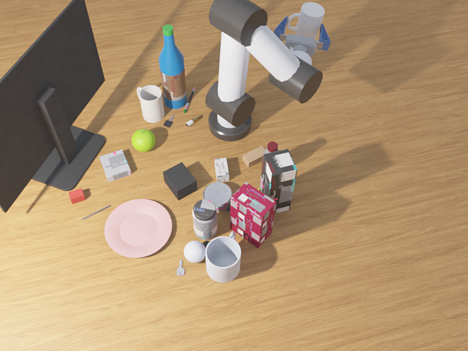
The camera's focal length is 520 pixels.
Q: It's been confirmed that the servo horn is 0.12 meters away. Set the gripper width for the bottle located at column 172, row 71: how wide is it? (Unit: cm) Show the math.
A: Distance from the camera ≈ 158.8 cm
Edge pixels: (160, 68), (183, 65)
Span in the image = √((183 - 160)² + (68 - 65)²) = 23 px
Physical span = distance from the camera · span in the image / focal length = 158.8 · 23 / 520 = 7.0 cm
